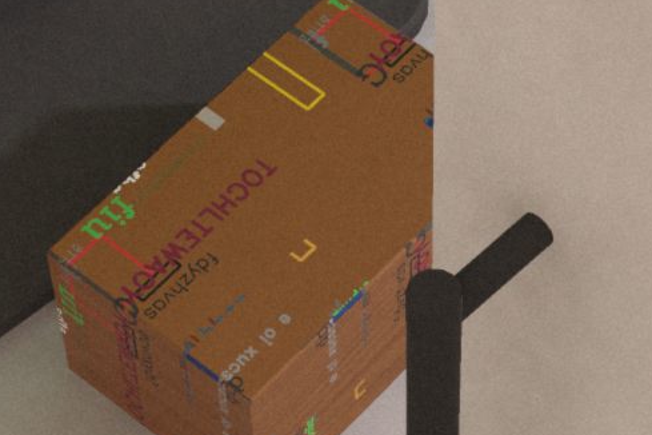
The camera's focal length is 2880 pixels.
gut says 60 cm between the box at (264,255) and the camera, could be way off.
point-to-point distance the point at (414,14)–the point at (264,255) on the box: 14.6 cm
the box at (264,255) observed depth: 80.5 cm
